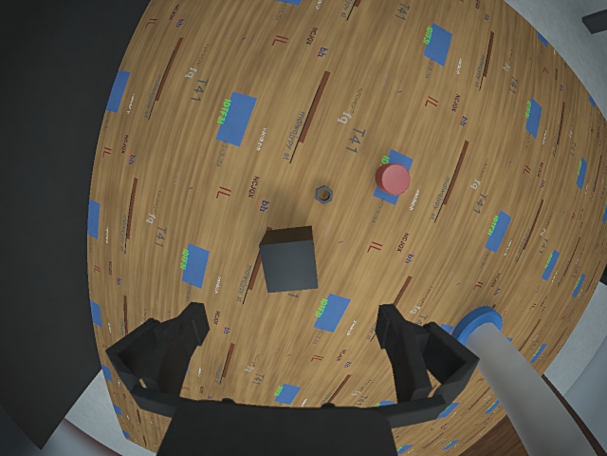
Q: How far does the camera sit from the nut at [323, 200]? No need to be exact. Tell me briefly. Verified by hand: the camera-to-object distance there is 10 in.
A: 10 in, as you mentioned.
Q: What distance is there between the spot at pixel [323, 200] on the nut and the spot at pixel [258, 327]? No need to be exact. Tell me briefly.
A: It comes to 7 in.
